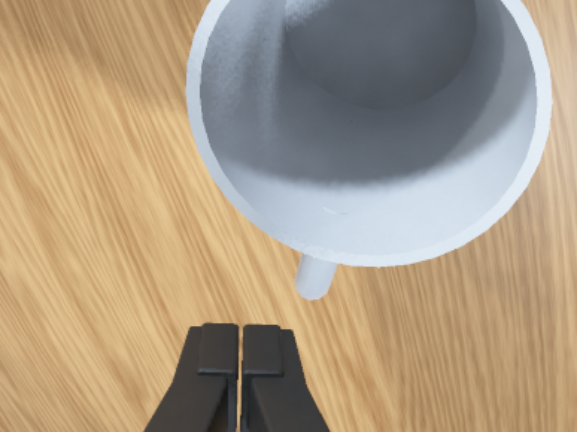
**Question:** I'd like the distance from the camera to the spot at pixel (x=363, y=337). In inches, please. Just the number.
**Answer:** 11.1

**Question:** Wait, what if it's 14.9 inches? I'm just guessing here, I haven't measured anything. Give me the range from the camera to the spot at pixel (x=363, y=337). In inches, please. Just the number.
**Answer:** 11.1

